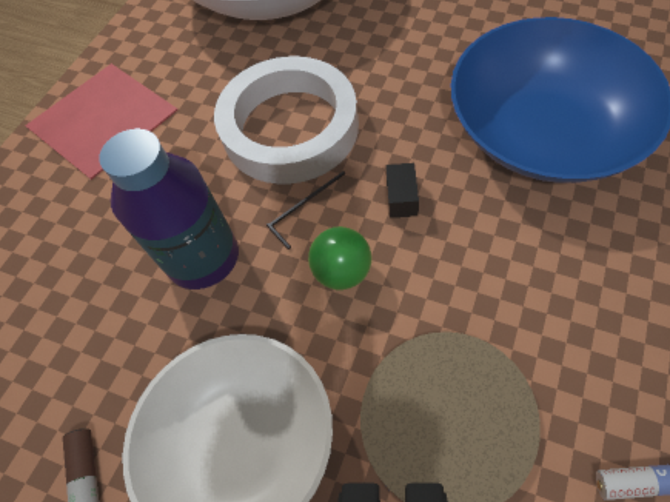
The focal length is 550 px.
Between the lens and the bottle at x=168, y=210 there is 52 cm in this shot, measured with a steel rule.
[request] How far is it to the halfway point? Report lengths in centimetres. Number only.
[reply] 26
